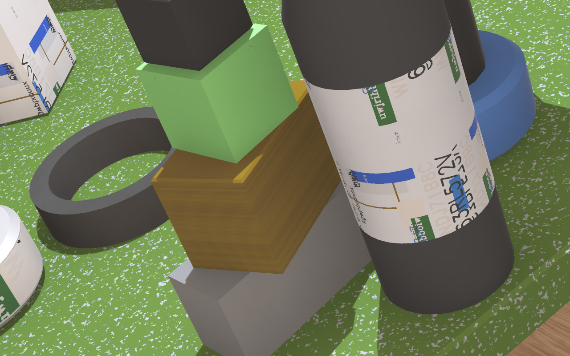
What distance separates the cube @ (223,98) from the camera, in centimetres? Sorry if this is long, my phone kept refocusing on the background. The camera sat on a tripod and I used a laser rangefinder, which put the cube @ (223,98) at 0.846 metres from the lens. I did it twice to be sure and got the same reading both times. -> 84.6 centimetres
